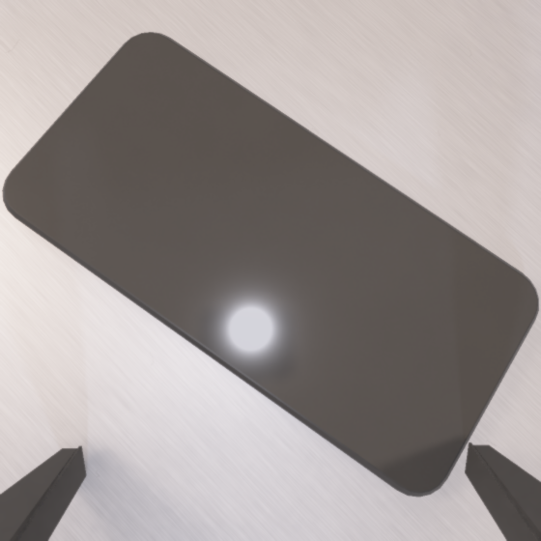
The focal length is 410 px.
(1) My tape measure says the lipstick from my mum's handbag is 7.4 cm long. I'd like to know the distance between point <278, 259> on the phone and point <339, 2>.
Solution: 10.1 cm.
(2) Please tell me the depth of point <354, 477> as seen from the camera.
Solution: 12.2 cm.
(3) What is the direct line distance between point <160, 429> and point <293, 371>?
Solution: 4.3 cm.
